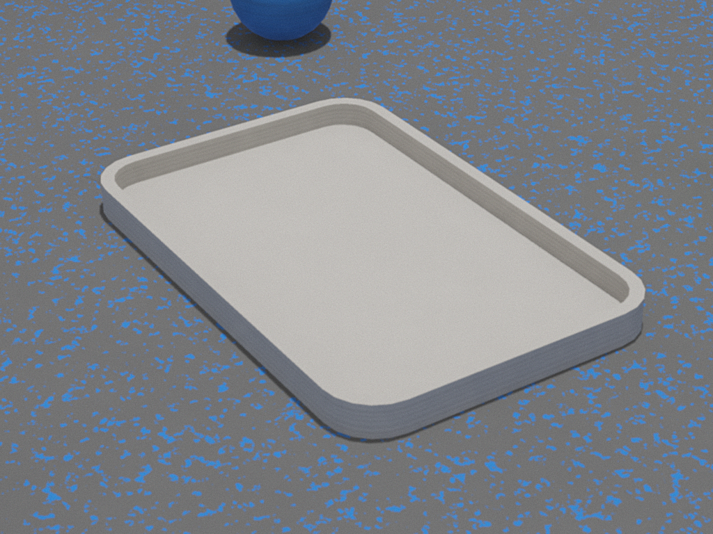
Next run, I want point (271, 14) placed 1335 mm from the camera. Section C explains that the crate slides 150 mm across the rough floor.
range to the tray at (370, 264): 541 mm
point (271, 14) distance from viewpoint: 675 mm
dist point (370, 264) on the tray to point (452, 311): 37 mm
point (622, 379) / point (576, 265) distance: 56 mm
